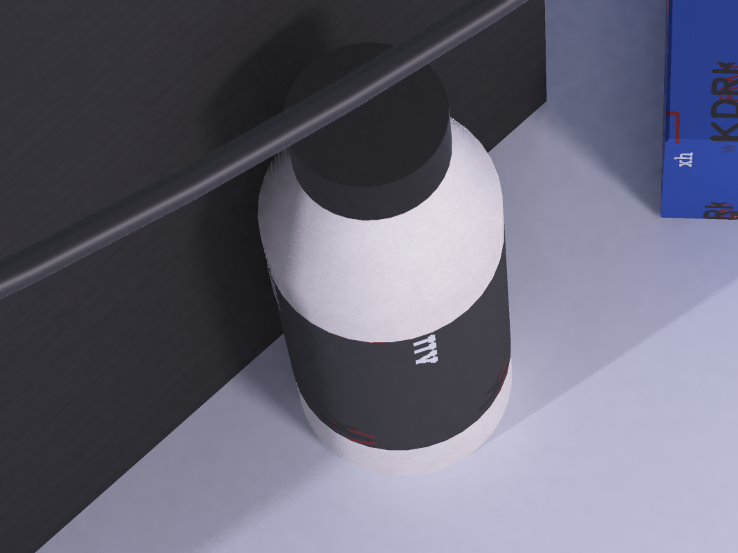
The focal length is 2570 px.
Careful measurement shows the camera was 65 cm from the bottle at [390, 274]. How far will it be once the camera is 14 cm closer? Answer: 51 cm.
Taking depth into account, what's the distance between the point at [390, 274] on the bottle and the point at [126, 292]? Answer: Approx. 7.9 cm.
